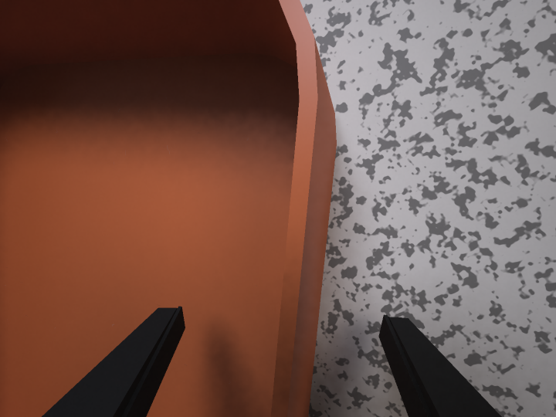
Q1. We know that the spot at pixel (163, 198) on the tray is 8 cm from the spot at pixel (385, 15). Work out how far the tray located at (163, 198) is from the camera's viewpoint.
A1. about 9 cm

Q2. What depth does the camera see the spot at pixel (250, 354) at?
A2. about 8 cm

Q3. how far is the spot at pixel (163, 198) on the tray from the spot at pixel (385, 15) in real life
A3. 8 cm

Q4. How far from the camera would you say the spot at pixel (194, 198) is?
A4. about 8 cm

